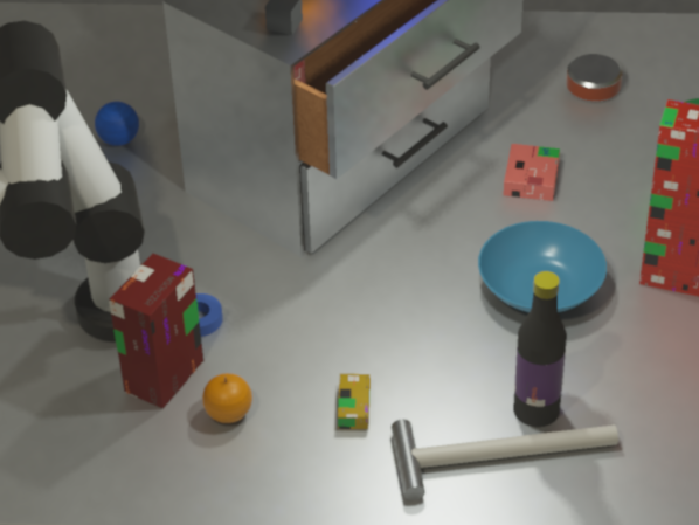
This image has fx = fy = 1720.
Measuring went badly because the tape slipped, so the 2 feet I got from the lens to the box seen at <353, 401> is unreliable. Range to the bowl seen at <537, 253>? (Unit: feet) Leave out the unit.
7.9
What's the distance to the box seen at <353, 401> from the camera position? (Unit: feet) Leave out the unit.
7.2
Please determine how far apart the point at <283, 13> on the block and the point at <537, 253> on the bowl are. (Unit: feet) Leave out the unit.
1.6
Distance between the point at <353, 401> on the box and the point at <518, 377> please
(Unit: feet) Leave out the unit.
0.7
